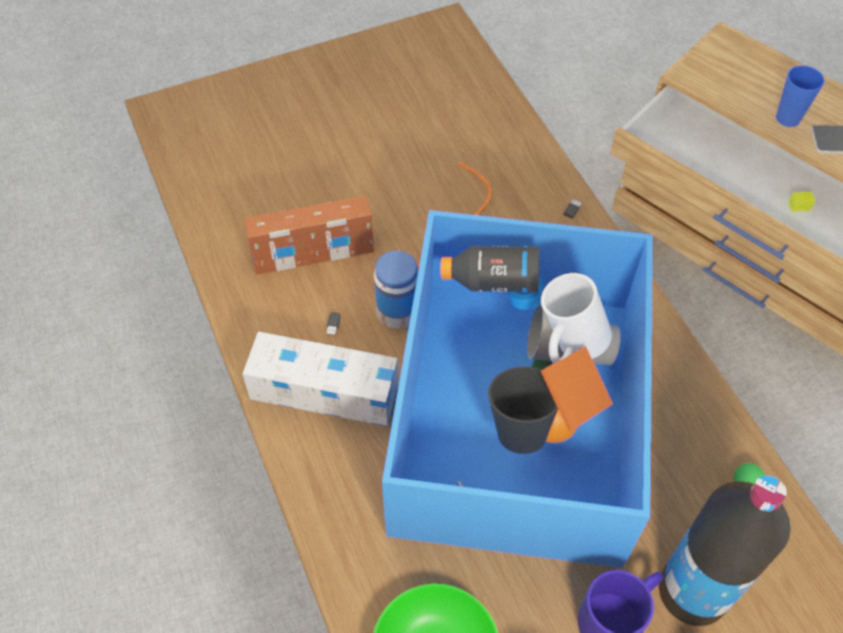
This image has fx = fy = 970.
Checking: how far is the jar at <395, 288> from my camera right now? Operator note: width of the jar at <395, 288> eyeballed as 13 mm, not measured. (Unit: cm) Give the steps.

True span ≈ 5.5 cm
Opposite edges: (375, 290), (415, 290)
Span in pixels = 415 - 375 = 40 px
Depth = focal length × true span / span in pixels = 970 × 5.5 / 40 = 133.4 cm
